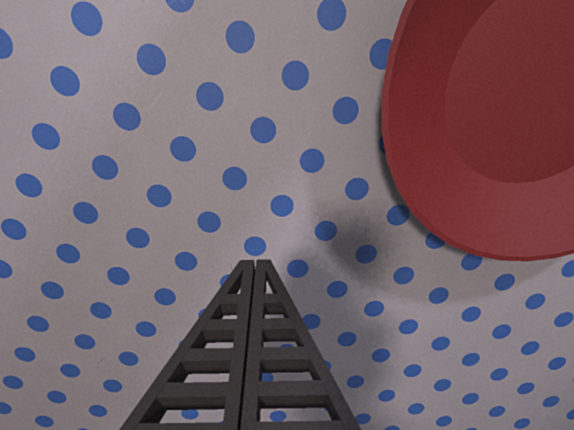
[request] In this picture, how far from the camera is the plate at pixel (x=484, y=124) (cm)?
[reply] 16.3 cm
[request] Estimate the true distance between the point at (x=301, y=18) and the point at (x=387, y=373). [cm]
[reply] 23.7 cm
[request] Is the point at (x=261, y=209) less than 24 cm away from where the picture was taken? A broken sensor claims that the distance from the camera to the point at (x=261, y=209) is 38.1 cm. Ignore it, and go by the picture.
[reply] yes
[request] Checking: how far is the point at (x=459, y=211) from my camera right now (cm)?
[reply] 16.9 cm
